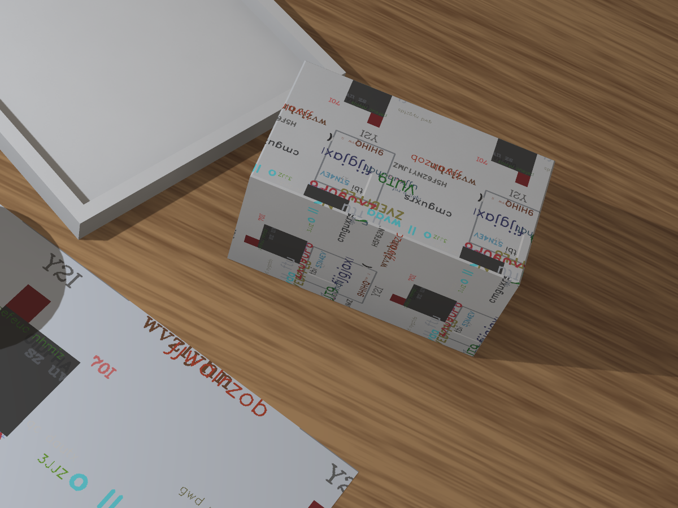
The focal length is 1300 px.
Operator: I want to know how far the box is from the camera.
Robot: 569 mm
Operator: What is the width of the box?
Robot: 126 mm
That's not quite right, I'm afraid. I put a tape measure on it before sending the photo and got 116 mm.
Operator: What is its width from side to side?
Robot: 116 mm
